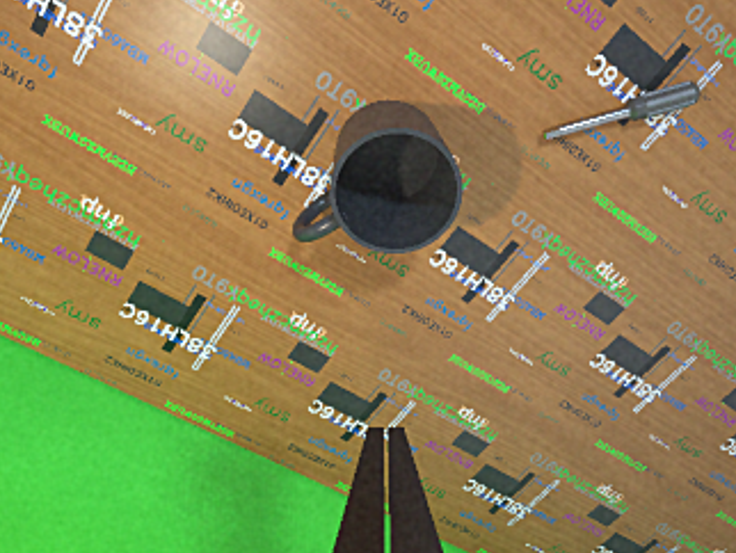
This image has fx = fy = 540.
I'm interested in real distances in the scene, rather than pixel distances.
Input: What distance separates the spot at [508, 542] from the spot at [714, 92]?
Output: 17.8 in.
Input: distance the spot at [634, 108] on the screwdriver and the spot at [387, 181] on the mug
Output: 6.7 in.
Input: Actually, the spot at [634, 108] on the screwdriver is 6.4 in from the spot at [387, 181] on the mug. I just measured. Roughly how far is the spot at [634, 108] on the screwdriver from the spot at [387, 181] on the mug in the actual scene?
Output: 6.4 in.
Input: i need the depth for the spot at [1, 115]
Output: 13.3 in.
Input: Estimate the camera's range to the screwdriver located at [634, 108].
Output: 12.8 in.
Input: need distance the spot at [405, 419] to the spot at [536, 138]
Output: 9.9 in.
